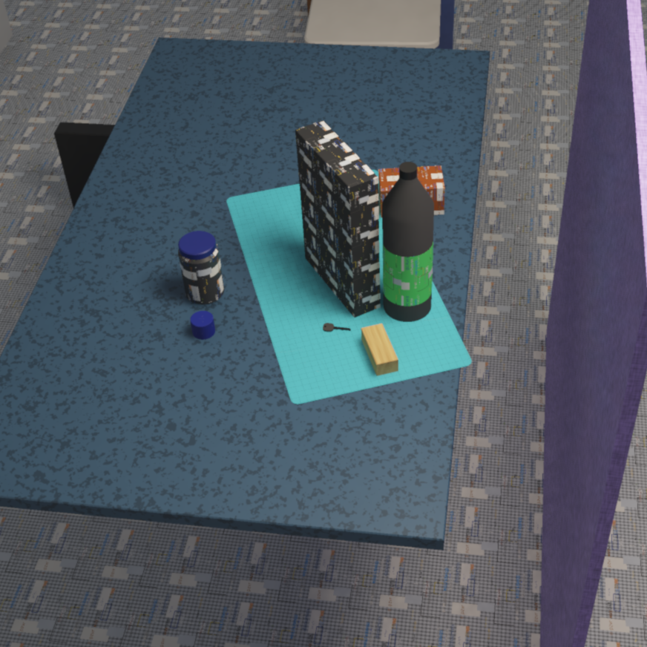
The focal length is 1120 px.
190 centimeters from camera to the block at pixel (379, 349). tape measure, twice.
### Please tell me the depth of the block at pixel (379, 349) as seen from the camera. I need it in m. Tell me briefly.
The answer is 1.9 metres.

